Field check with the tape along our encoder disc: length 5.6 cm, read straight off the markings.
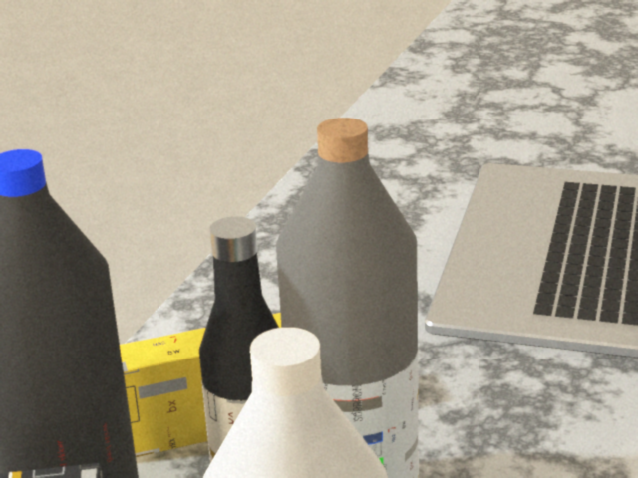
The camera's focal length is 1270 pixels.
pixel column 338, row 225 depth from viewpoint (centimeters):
75.4
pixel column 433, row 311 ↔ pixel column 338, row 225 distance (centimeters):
39.3
